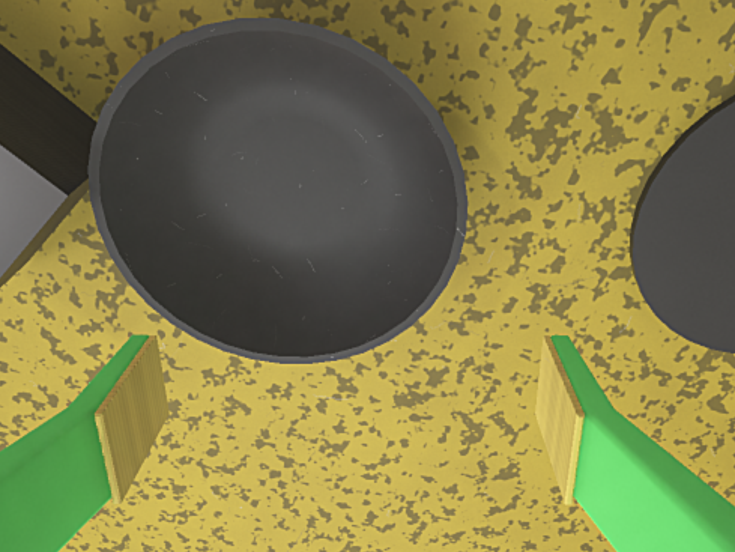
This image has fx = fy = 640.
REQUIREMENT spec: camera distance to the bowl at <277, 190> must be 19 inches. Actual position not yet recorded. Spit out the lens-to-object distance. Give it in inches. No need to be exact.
8

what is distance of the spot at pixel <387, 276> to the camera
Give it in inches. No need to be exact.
8

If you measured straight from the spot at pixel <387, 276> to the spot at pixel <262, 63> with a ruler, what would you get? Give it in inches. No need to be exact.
3

